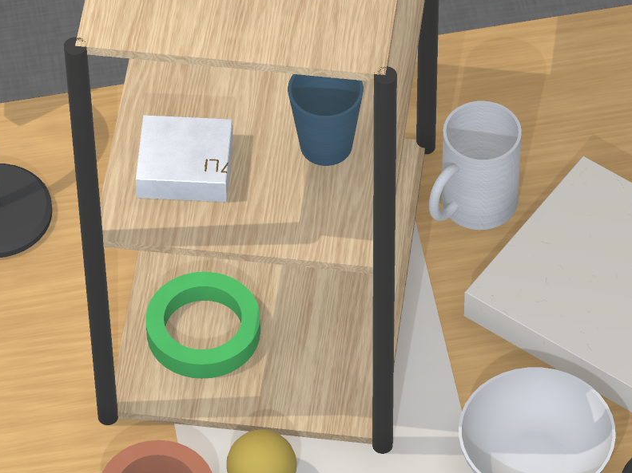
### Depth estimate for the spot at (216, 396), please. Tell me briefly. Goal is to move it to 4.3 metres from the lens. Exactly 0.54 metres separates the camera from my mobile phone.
The camera is 3.9 metres from the spot at (216, 396).

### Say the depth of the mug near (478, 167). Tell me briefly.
3.9 metres from the camera.

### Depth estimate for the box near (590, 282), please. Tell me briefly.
It's 3.9 metres away.

